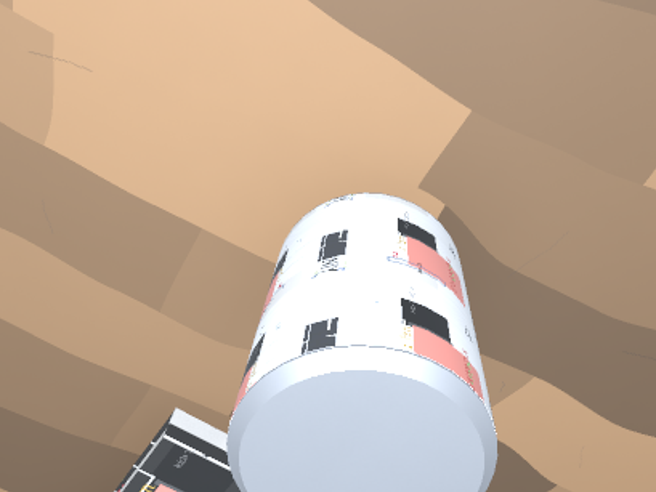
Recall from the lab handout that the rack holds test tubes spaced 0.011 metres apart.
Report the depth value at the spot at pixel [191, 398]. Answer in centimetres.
31.2 cm
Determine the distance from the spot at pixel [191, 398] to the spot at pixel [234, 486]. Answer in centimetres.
4.5 cm
